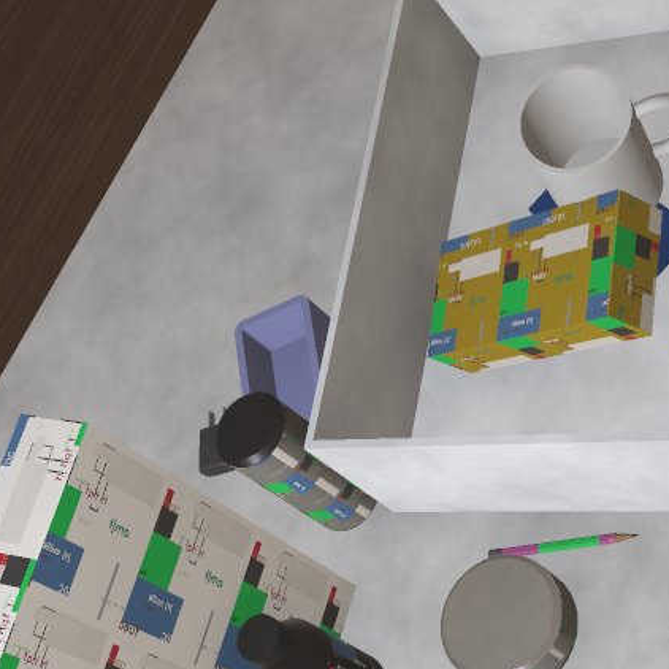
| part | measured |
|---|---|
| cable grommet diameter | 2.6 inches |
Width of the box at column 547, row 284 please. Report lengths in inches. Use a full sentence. Width-wise, the box at column 547, row 284 comes in at 3.7 inches.
